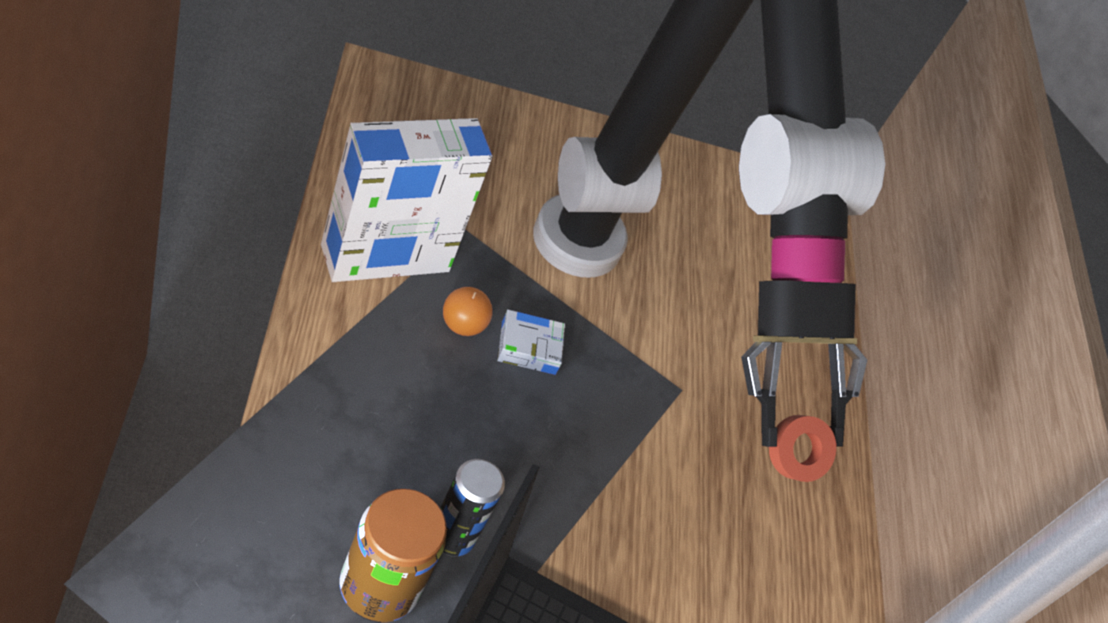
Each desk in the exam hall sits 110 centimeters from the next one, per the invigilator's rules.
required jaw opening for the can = 5 centimeters
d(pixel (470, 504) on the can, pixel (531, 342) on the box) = 32 centimeters
